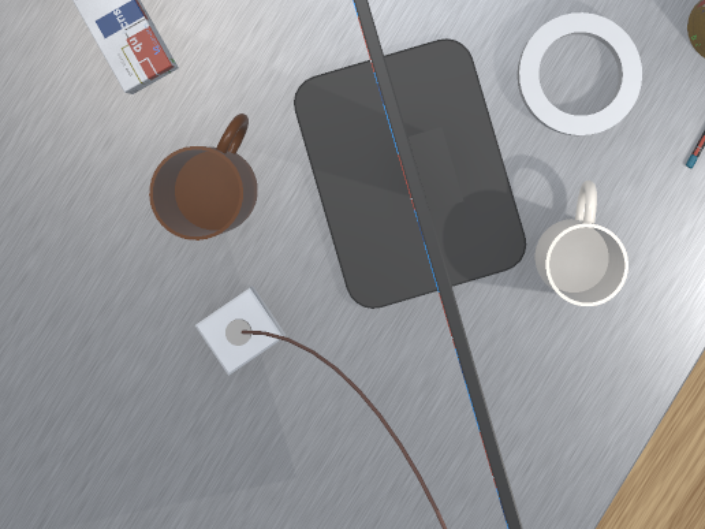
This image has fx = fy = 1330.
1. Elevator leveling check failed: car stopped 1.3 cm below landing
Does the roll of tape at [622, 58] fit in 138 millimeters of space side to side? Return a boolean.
True
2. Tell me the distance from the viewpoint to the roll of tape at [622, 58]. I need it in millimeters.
1198 millimeters.
